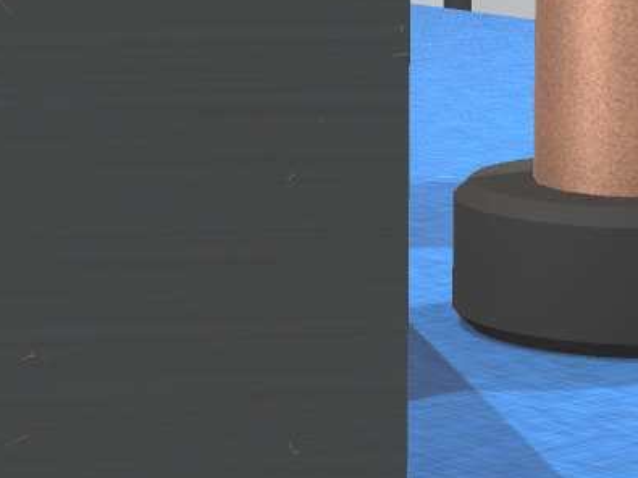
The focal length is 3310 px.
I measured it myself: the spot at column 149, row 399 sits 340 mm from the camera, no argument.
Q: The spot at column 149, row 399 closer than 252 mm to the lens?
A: No
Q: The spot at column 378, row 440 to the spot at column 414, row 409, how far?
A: 172 mm
